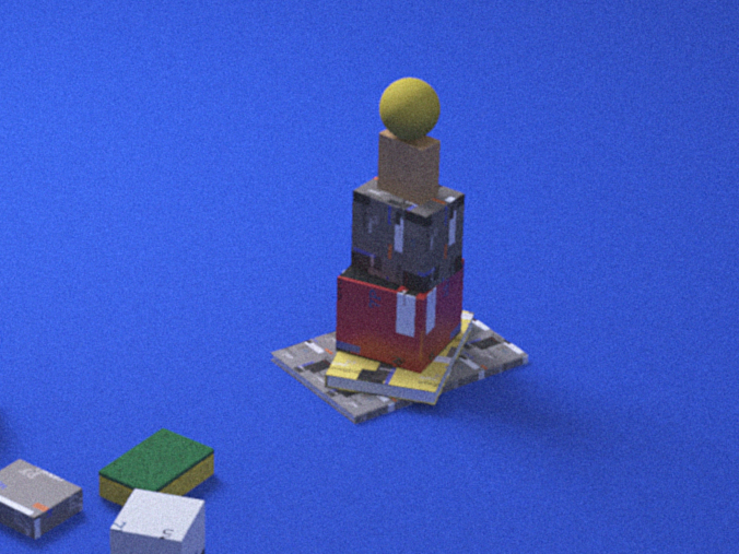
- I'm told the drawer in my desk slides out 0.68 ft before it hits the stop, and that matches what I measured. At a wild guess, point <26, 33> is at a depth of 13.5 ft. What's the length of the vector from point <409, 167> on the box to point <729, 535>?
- approx. 1.7 ft
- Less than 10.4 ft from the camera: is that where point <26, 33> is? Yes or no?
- no
